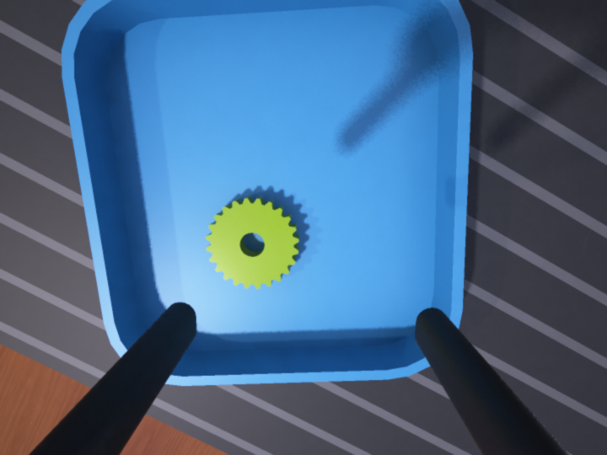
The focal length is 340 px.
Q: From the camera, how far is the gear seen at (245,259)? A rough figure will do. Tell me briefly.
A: It's about 0.22 m away.
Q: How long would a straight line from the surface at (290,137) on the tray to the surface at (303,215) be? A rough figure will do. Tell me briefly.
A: My estimate is 0.05 m.
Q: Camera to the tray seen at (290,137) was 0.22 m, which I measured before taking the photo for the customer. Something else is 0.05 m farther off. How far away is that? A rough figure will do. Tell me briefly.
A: It works out to 0.27 m.
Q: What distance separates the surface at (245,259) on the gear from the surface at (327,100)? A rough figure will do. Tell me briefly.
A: 0.12 m
